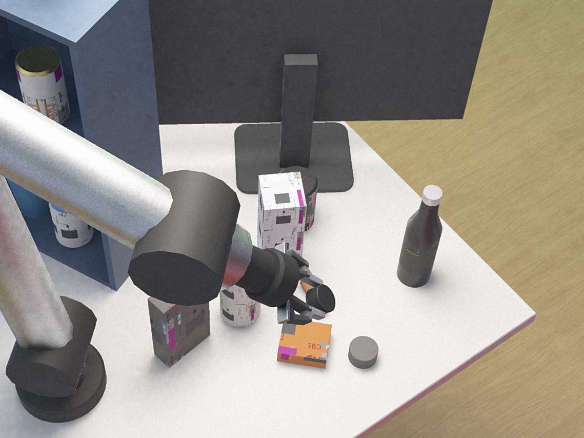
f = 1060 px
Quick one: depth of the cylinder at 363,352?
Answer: 1.73m.
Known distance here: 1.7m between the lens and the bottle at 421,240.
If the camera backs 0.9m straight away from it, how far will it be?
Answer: 2.6m.
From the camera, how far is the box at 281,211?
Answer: 1.66m.
